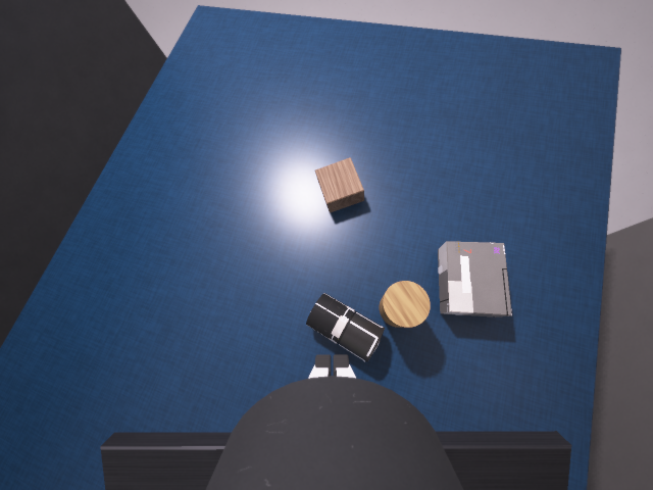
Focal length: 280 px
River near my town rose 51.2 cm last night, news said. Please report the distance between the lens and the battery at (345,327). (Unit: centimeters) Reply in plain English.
Depth: 22.9 cm.
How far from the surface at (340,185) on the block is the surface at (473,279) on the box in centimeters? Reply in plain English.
14.7 cm
